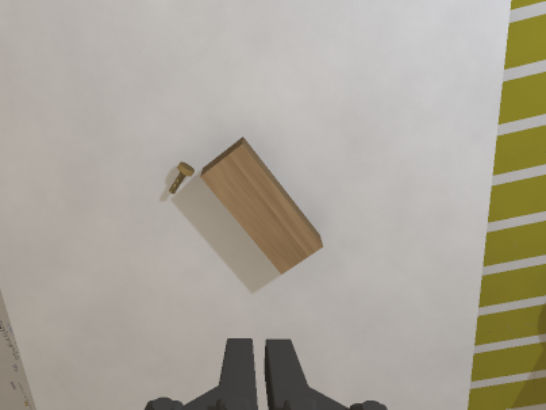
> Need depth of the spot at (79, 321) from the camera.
Looks like 42.1 centimetres.
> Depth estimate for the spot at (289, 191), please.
Looks like 39 centimetres.
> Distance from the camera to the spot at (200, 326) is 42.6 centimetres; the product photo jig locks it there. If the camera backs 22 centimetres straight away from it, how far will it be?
Going by the figure you gave, it's 64.6 centimetres.
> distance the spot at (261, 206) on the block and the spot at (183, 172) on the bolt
5.9 centimetres
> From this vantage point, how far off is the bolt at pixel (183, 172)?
The camera is 37.1 centimetres from the bolt at pixel (183, 172).
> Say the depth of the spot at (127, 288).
It's 41.2 centimetres away.
